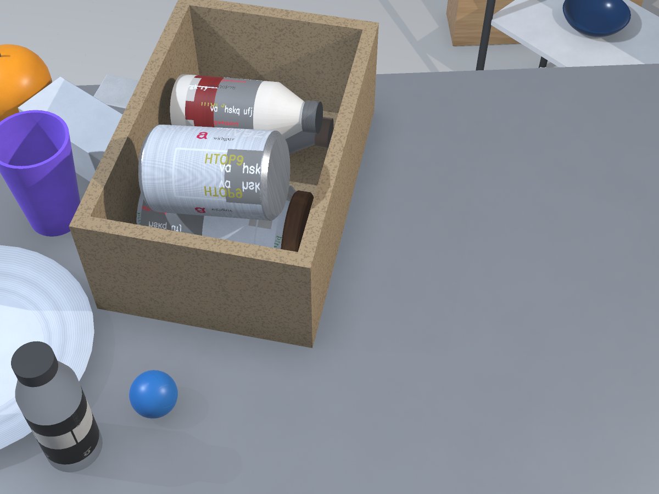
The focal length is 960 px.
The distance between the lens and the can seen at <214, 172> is 762 mm.
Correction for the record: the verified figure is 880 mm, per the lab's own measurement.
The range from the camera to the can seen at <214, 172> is 880 mm.
